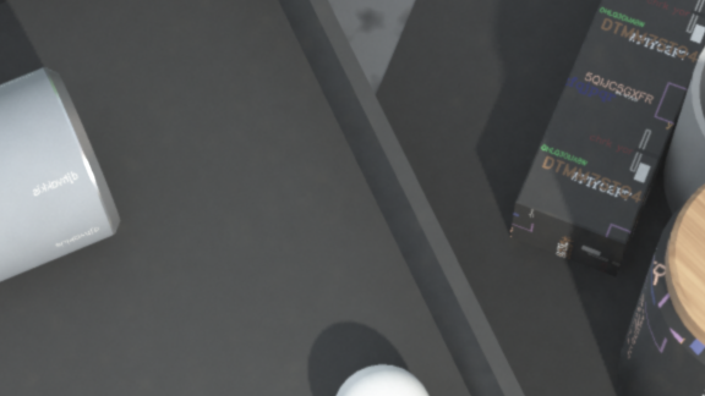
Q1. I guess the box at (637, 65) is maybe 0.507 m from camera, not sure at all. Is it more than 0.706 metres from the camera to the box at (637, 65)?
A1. yes

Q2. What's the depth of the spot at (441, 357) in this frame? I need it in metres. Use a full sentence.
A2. The spot at (441, 357) is at a depth of 0.835 metres.

